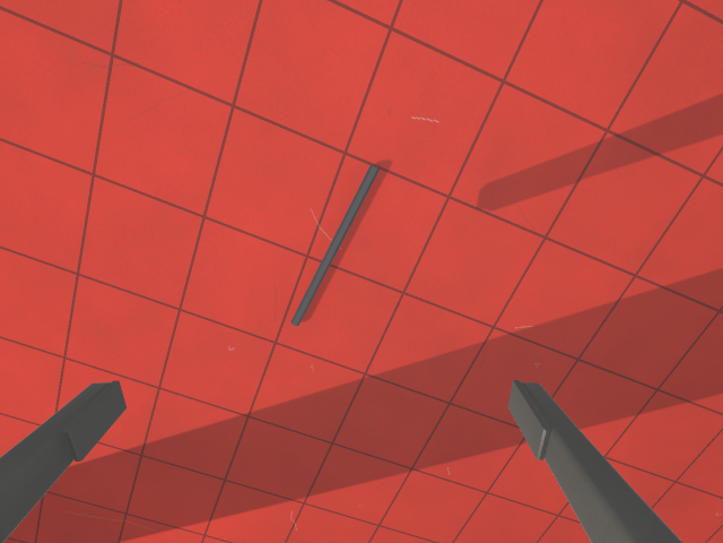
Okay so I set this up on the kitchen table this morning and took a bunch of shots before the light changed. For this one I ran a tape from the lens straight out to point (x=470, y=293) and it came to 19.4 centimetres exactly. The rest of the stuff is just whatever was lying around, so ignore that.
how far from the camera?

19.4 centimetres from the camera.

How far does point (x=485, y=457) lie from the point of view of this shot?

23 centimetres from the camera.

